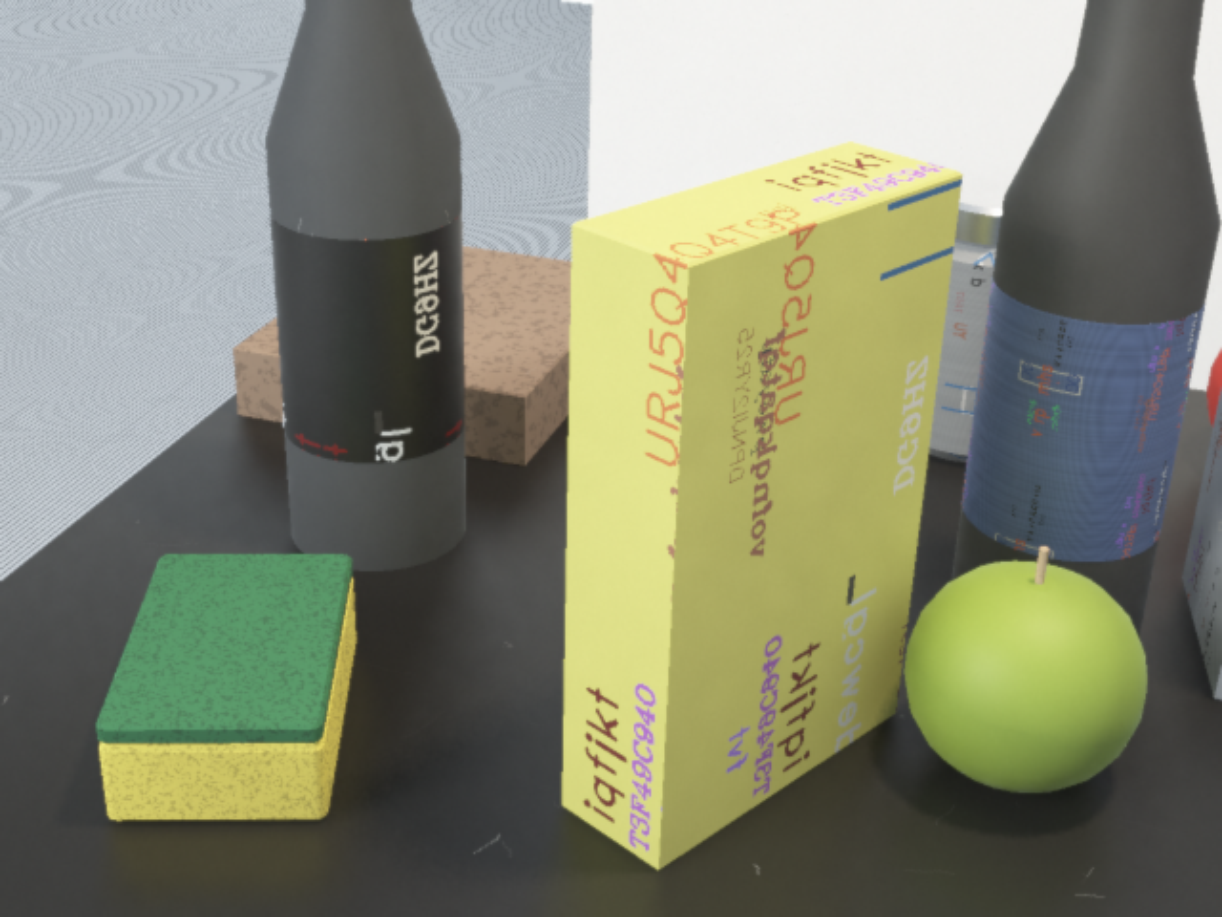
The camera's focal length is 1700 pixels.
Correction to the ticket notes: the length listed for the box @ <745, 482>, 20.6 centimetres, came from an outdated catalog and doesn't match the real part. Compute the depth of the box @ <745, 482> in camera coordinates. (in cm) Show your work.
Real span ≈ 17.5 cm
Endpoints: (690, 847), (772, 164)
Span in the image = √((772 − 690)² + (847 − 164)²) = 688 px
Distance = focal length × real span / span in the image = 1700 × 17.5 / 688 = 43.2 cm
